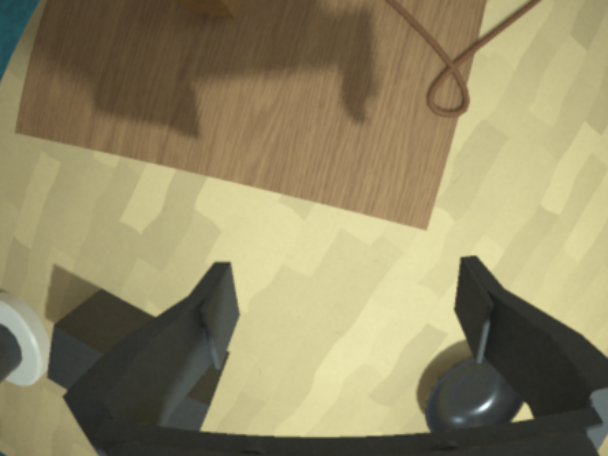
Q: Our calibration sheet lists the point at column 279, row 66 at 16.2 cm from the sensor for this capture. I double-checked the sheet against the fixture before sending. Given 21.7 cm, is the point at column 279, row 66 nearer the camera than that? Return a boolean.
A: true
